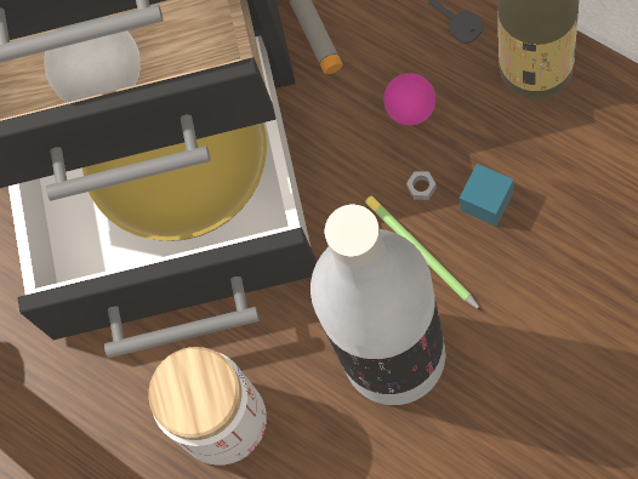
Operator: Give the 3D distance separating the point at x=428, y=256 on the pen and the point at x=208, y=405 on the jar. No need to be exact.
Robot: Estimated: 22 centimeters.
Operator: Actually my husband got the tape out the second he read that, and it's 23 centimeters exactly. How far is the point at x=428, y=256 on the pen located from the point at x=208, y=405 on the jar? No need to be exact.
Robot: I get 23 centimeters.
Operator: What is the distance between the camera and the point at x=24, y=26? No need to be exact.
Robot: It's 104 centimeters away.
